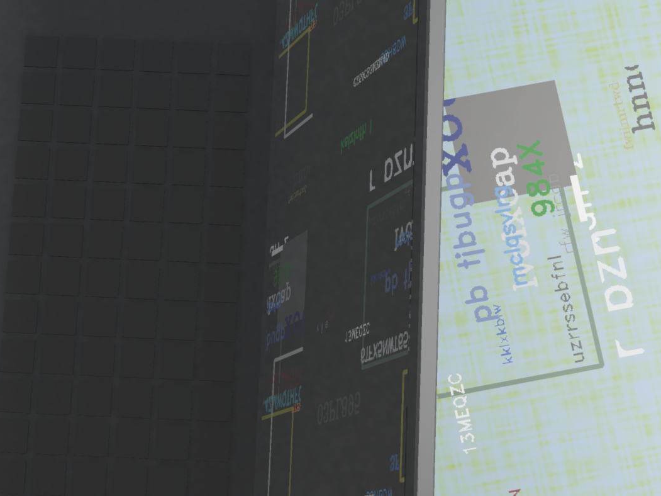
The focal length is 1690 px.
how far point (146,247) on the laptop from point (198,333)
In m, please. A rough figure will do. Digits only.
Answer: 0.05
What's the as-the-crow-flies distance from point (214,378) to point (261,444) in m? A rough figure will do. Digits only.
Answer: 0.04
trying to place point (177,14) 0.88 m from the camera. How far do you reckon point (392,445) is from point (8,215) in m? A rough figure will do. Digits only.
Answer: 0.27
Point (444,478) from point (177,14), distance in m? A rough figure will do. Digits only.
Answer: 0.26
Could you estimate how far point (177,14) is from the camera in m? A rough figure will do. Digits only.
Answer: 0.84
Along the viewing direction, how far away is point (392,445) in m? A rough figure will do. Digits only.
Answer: 0.63
